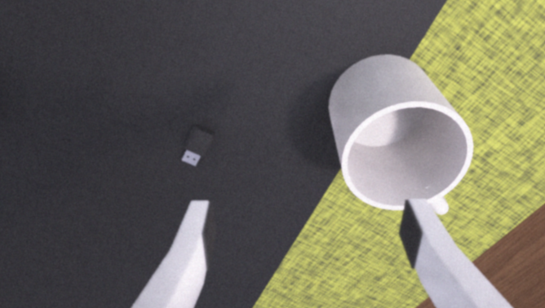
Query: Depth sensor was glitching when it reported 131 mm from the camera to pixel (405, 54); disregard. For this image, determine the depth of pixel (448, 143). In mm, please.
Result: 261
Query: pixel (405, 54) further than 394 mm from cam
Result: No.
